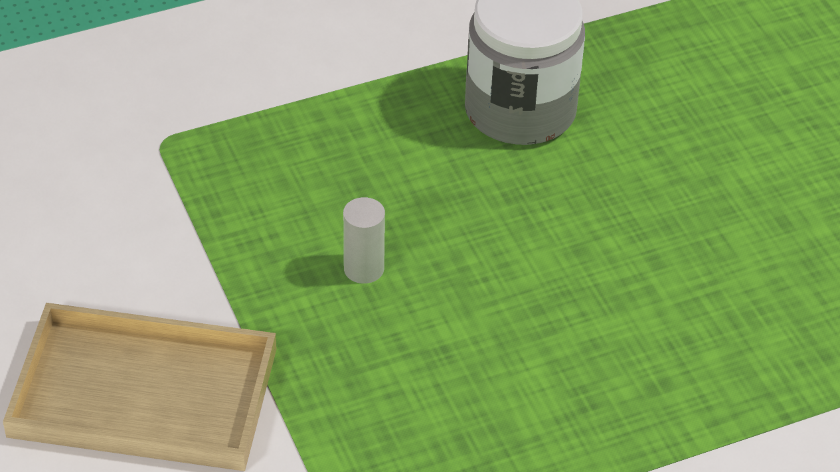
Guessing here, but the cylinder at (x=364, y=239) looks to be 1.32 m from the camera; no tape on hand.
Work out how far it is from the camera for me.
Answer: about 1.43 m
